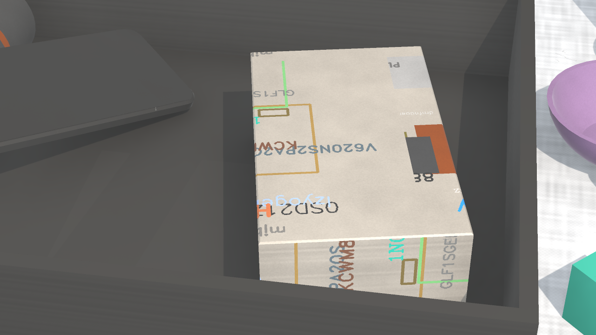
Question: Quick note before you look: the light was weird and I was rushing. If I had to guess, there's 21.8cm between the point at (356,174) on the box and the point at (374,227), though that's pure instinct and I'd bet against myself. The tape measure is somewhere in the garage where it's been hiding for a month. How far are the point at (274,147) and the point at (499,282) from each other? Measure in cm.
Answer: 13.3cm.

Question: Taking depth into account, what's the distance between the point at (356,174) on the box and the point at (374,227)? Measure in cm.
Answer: 4cm.

